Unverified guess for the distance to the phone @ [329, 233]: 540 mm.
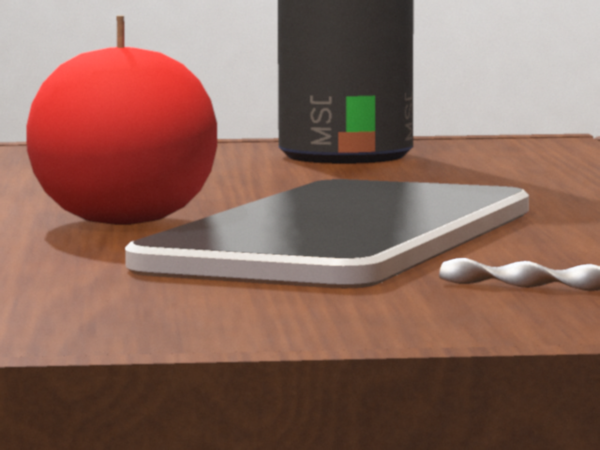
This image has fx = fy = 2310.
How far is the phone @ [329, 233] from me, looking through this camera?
660 mm
